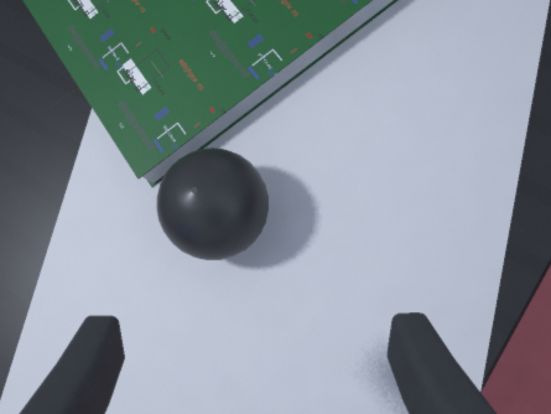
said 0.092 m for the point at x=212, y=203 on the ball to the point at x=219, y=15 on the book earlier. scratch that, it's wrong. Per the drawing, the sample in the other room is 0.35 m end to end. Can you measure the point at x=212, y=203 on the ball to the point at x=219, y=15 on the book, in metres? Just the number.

0.125

